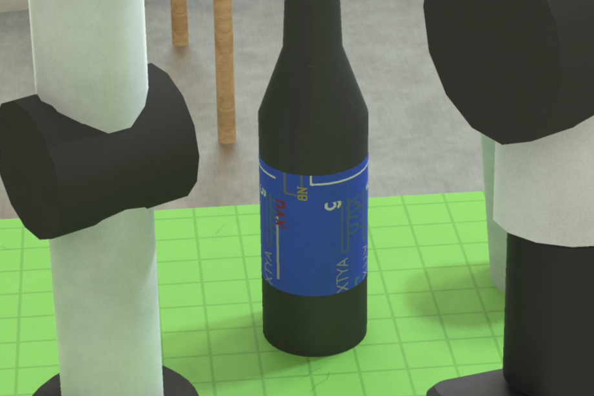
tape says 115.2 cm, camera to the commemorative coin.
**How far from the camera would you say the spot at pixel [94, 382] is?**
Estimated at 95.6 cm.

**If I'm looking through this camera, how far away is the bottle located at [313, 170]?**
Around 103.4 cm.

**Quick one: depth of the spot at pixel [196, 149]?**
It's roughly 91.5 cm from the lens.

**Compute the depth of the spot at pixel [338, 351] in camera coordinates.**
Roughly 109.1 cm from the viewpoint.

